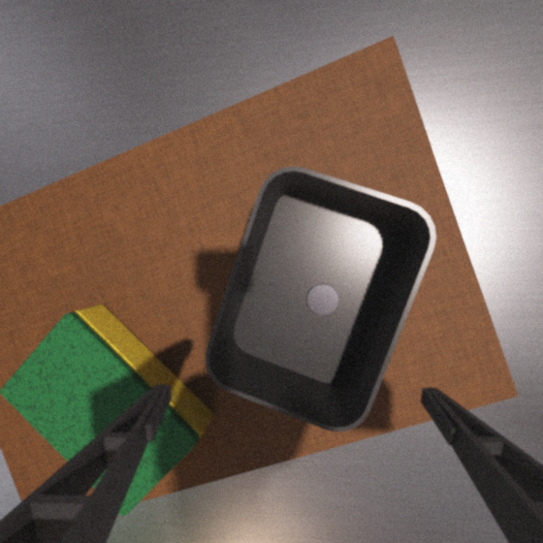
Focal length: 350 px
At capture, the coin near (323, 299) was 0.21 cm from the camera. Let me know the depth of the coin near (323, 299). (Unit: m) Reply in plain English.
It looks closer to 0.215 meters, so I'd double-check that 0.21 cm.
